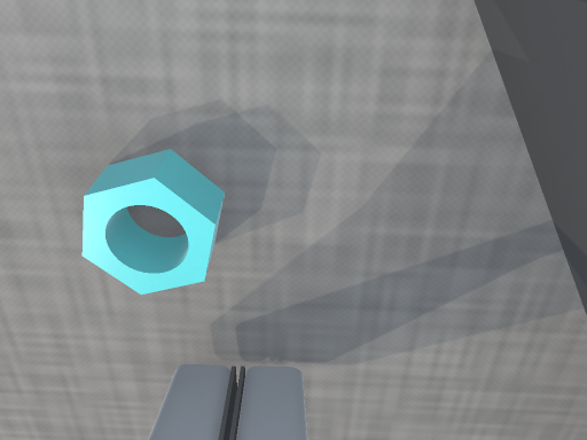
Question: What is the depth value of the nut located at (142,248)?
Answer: 7 cm

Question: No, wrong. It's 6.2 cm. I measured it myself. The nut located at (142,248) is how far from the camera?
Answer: 6.2 cm

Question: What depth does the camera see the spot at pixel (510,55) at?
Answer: 4.4 cm

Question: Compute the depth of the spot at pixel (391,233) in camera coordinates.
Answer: 6.4 cm

